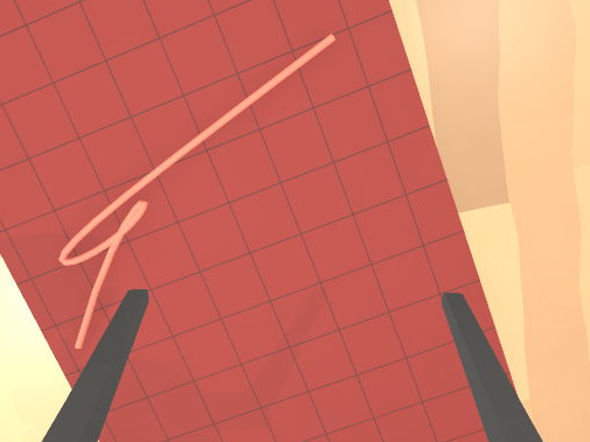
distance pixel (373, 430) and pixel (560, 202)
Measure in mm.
172
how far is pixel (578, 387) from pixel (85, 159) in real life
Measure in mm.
314
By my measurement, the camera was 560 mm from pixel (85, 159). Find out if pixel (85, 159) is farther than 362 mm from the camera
yep
